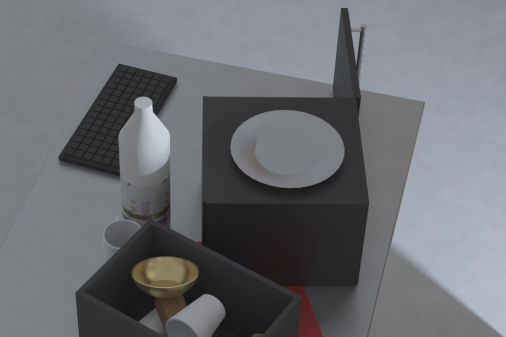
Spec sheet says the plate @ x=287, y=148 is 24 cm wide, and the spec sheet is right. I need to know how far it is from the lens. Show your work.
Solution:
Actual size ~ 24.0 cm, as given
Opposite edges: (231, 148), (344, 148)
Size in the image = 344 - 231 = 113 px
Focal length ~ 1330 px
Depth = focal length * actual size / size in the image = 1330 * 24.0 / 113 = 282.5 cm
